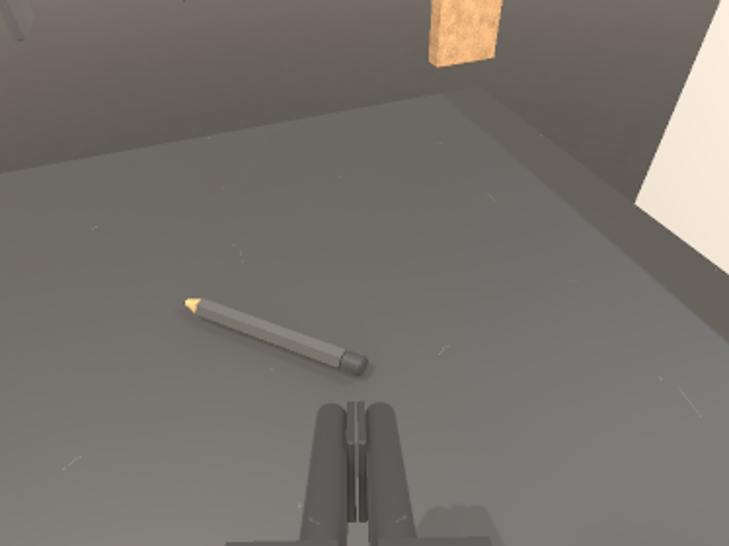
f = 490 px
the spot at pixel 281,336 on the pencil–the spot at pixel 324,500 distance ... 142 millimeters
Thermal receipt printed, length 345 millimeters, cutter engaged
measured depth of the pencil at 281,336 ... 228 millimeters
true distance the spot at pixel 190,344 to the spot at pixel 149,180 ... 165 millimeters
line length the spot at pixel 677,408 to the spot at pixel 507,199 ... 159 millimeters
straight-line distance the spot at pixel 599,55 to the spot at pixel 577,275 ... 2281 millimeters
